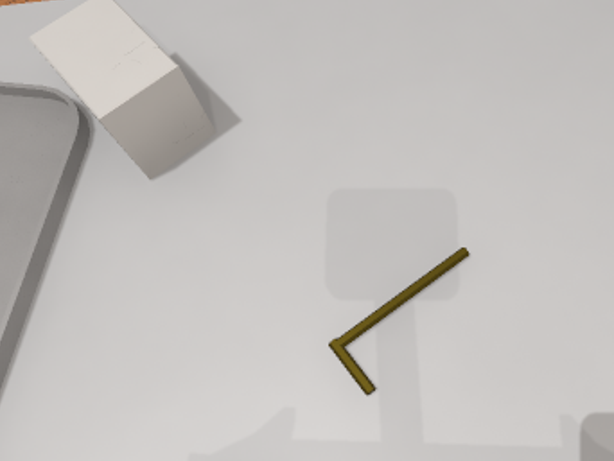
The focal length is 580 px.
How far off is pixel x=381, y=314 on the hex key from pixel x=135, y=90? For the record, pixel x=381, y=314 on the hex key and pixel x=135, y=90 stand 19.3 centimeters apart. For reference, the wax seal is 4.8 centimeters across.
Straight line: 19.3 centimeters.
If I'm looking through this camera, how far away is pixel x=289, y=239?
38.7 centimeters from the camera.
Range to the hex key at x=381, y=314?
Depth: 34.5 centimeters.
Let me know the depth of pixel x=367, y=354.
The camera is 34.2 centimeters from pixel x=367, y=354.
